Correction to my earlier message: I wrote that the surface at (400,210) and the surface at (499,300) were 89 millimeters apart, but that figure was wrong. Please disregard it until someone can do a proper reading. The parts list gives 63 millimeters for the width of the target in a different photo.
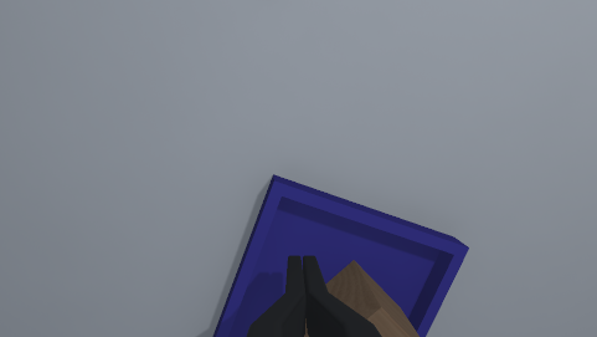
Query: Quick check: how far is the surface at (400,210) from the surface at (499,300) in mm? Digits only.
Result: 88
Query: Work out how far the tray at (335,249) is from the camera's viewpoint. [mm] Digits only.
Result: 182
